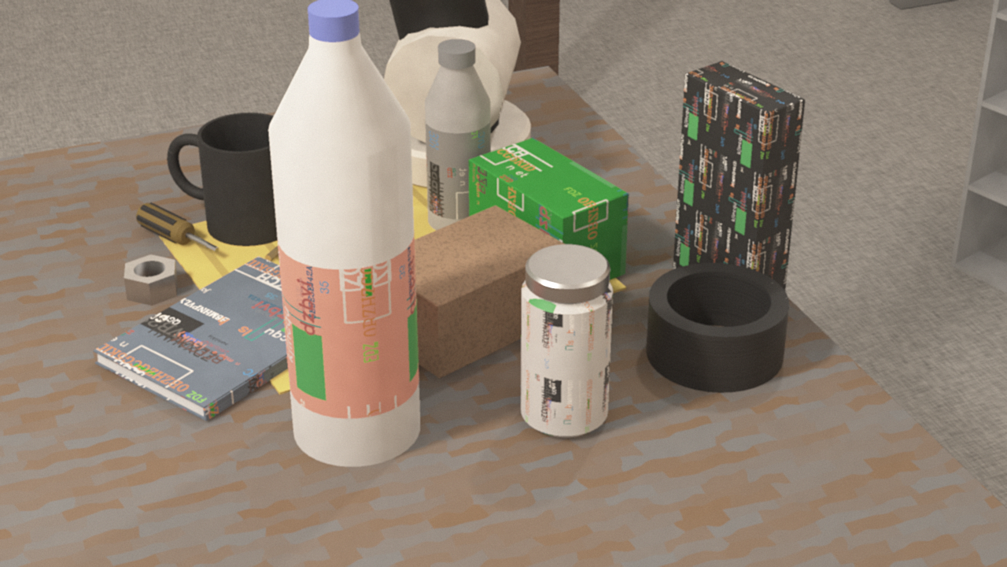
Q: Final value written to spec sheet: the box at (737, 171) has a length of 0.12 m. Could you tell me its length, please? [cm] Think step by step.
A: Actual size = 12.0 cm (given)
So the length is 12.0 cm.
